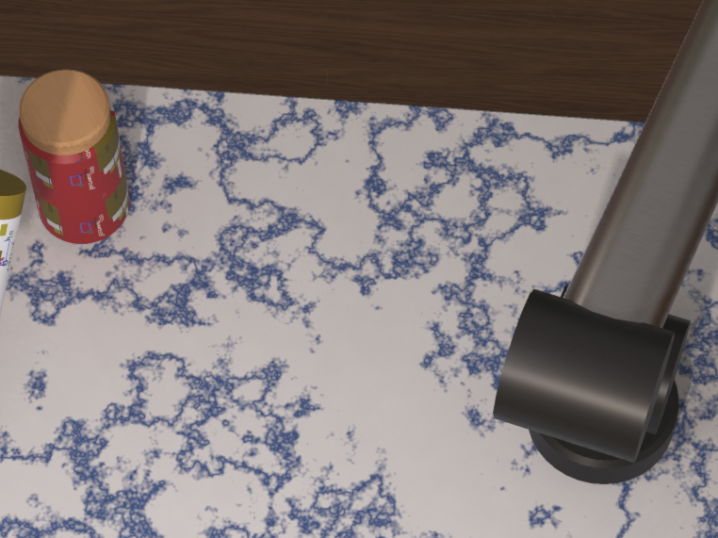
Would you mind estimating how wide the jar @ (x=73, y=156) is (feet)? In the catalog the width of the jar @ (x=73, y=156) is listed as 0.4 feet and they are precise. 0.4 feet.
